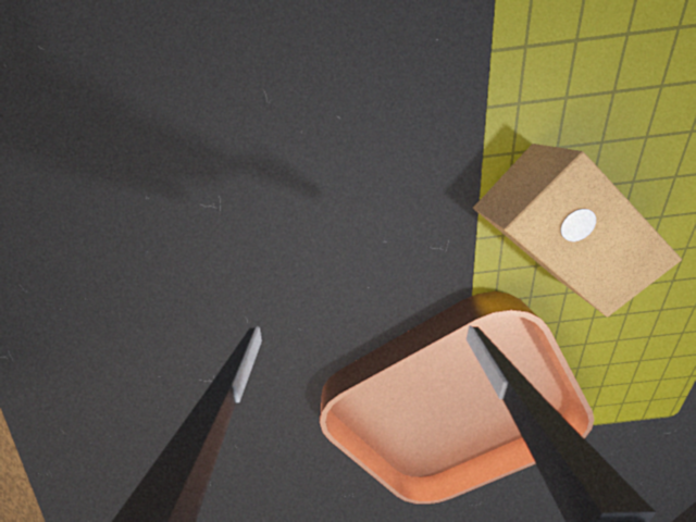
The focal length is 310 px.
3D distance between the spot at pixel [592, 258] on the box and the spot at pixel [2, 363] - 0.53 meters
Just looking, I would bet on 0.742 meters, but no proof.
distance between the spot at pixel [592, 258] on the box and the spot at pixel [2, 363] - 0.53 meters
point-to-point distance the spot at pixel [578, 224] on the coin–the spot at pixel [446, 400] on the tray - 0.236 meters
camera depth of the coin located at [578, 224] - 0.202 meters
